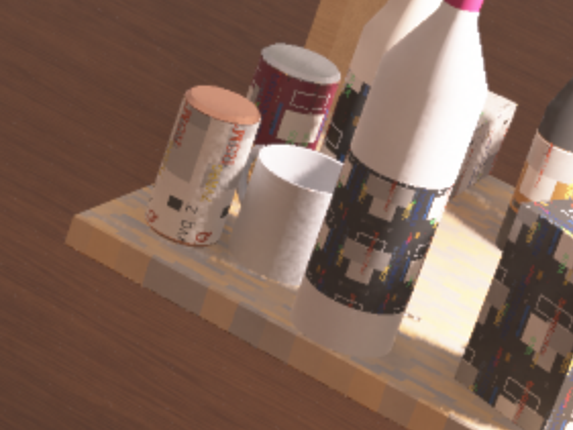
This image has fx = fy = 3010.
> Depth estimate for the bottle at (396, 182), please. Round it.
About 8 feet
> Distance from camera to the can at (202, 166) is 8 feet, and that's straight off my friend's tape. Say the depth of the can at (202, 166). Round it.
8 feet
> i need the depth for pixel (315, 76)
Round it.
About 9 feet
